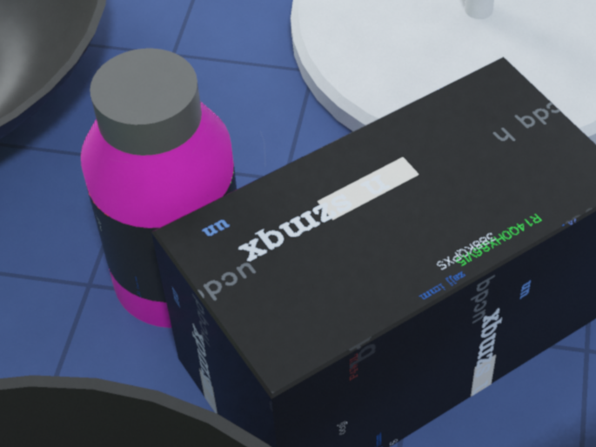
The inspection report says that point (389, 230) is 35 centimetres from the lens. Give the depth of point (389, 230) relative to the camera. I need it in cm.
35

